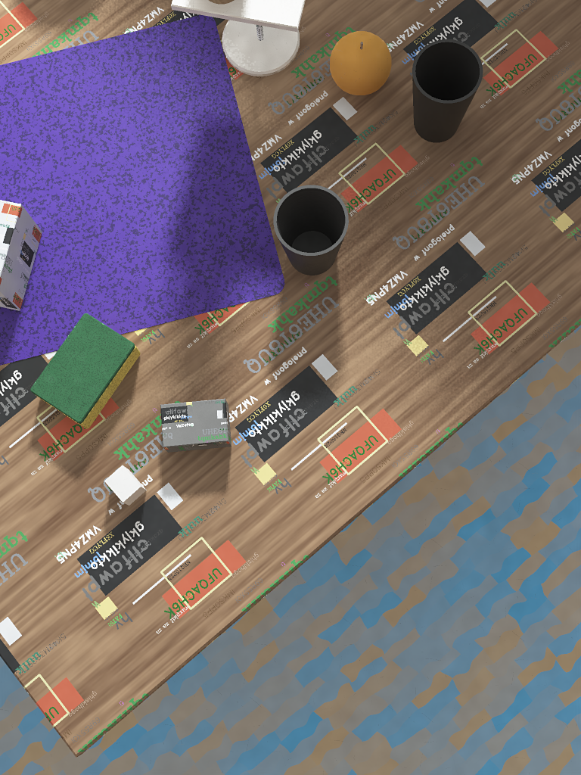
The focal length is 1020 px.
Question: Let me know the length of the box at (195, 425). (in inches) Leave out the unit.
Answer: 2.5

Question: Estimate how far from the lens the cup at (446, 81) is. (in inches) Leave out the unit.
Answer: 40

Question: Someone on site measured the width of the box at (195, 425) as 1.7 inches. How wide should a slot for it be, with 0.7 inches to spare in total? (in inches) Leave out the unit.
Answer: 2.4

